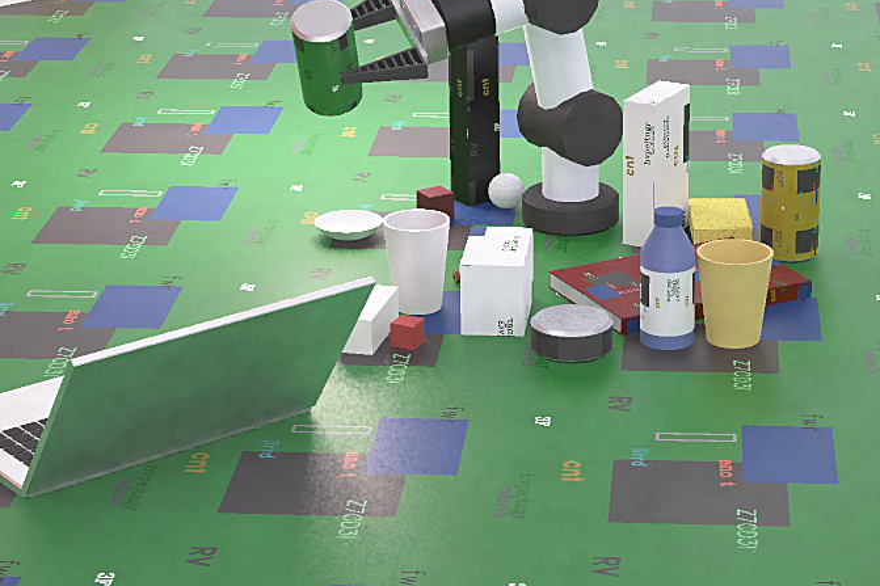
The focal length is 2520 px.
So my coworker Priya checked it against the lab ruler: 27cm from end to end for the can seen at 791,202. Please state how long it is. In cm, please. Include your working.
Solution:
Actual span ≈ 27.0 cm (as stated)
There's nothing to calculate: the length is 27.0 cm.
